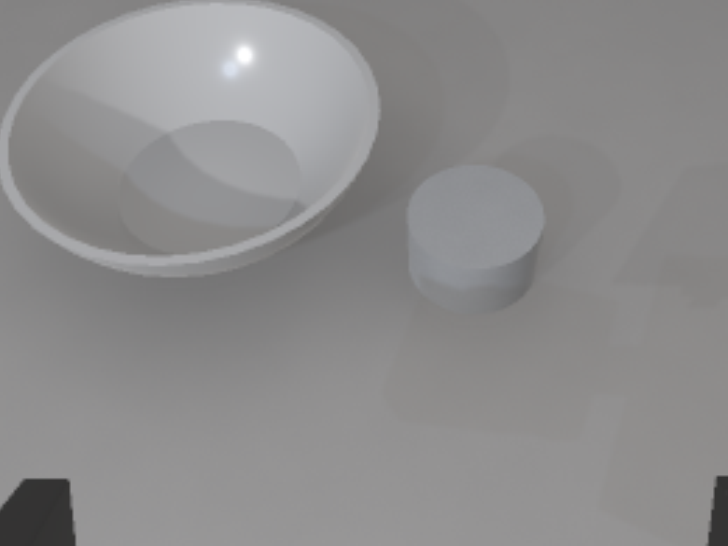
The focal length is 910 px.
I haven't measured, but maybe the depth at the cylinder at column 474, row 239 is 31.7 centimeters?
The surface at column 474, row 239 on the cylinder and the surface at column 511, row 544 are 7.8 centimeters apart.
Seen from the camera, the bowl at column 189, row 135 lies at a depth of 29.6 centimeters.
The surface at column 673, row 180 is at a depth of 27.9 centimeters.
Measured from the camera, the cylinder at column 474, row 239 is 24.2 centimeters away.
